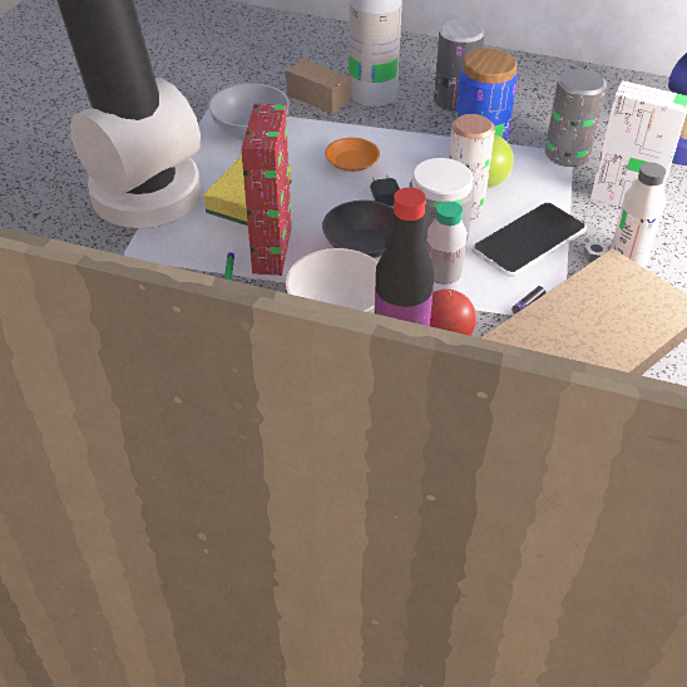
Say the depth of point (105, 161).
1.152 meters
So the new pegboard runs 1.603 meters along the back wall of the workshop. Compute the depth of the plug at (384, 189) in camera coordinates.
1.235 meters
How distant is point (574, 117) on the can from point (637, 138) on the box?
0.11 meters
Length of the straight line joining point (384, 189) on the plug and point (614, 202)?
0.313 meters
